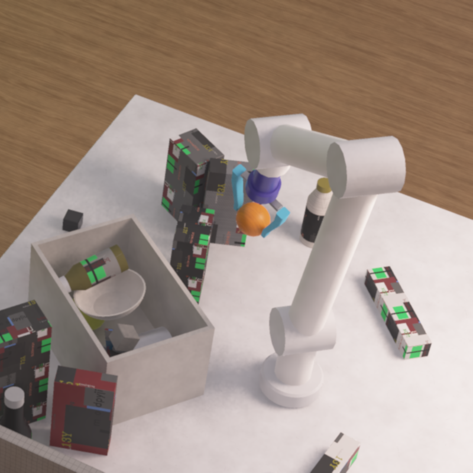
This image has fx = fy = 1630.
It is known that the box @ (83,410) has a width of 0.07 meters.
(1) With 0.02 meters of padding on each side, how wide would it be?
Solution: 0.11 meters
